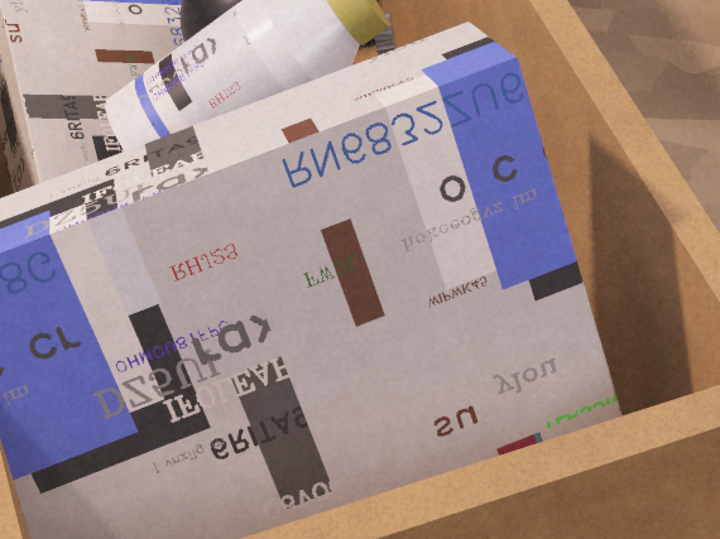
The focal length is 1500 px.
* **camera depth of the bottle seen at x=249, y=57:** 574mm
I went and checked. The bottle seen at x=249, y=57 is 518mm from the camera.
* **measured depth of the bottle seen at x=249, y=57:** 518mm
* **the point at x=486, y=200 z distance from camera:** 435mm
